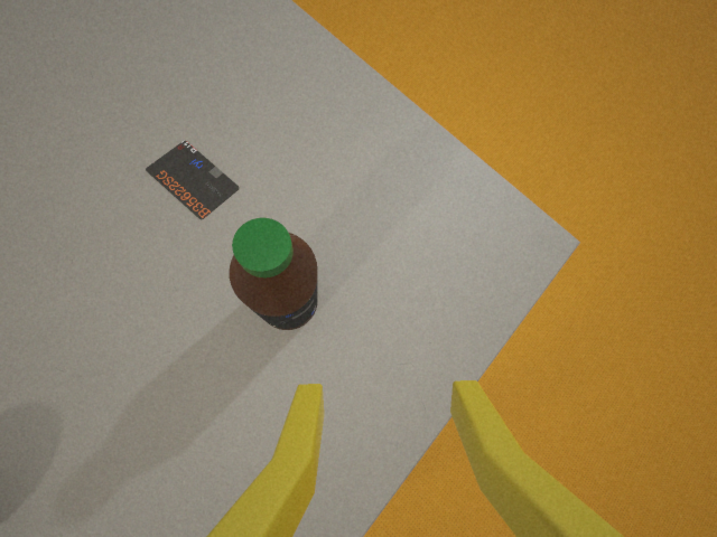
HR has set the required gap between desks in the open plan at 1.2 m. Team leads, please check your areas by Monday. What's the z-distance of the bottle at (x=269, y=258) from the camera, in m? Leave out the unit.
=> 0.165
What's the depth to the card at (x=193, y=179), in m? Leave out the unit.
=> 0.343
